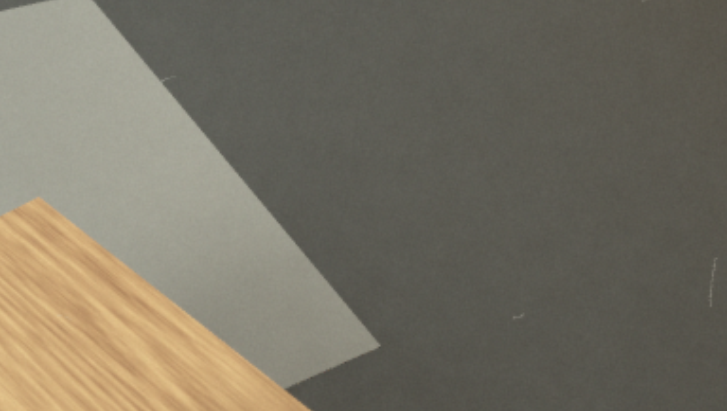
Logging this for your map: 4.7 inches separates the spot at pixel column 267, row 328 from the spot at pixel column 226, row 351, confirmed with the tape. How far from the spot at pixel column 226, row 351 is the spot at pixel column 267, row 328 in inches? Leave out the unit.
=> 4.7
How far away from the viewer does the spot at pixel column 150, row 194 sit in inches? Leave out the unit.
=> 14.4
